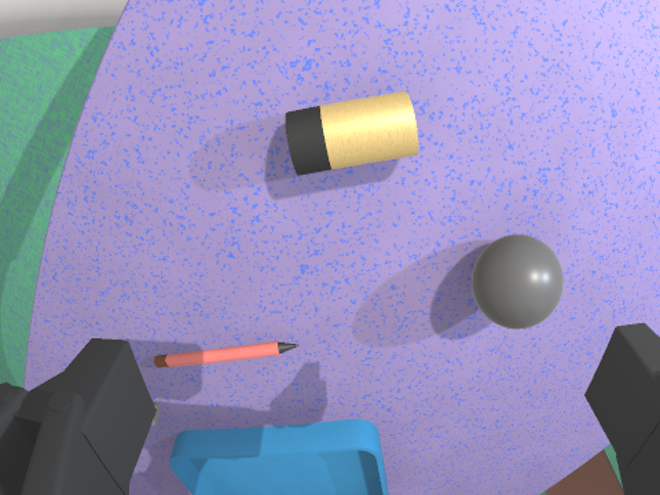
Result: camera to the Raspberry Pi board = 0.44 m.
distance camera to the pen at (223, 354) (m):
0.291
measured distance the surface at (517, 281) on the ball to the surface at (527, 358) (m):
0.133
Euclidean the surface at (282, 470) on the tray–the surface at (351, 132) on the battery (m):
0.333
